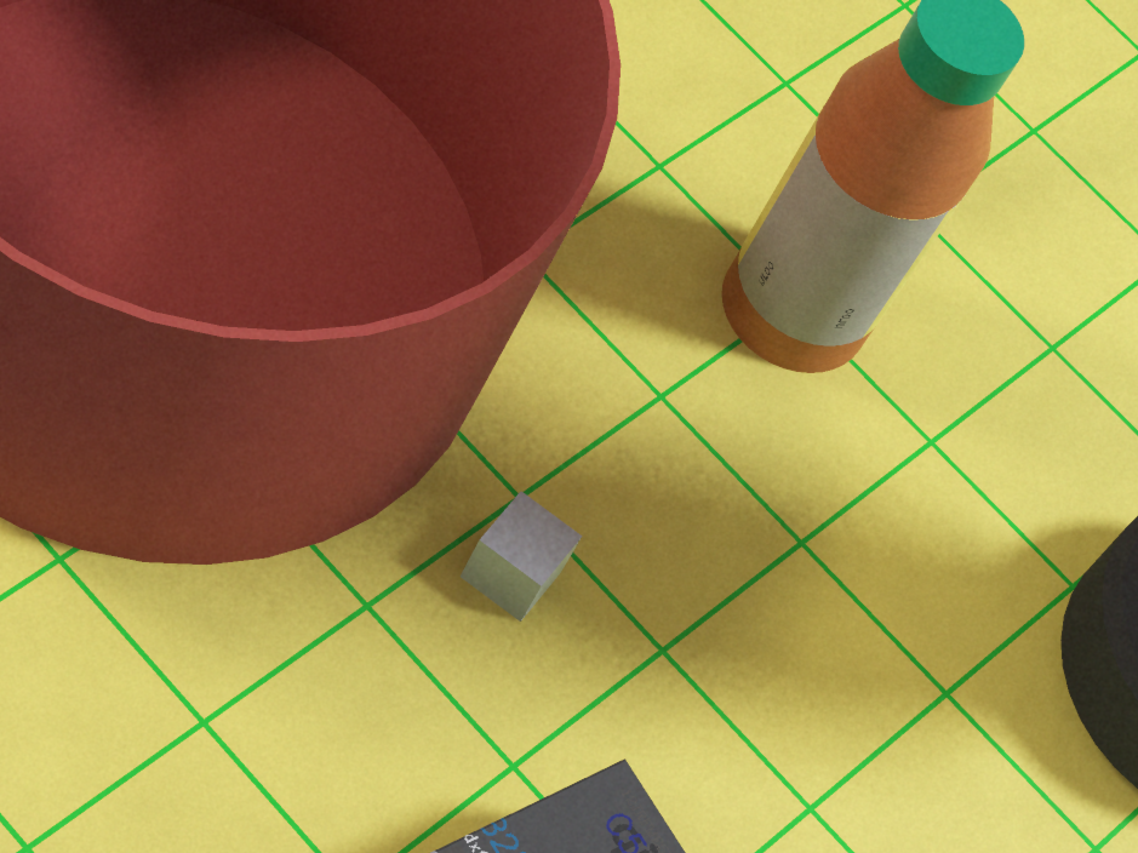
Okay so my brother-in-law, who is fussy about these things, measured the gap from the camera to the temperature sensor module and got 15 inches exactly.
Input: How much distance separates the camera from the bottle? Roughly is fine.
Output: about 31 inches
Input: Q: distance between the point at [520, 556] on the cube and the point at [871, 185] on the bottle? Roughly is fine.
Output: about 5 inches
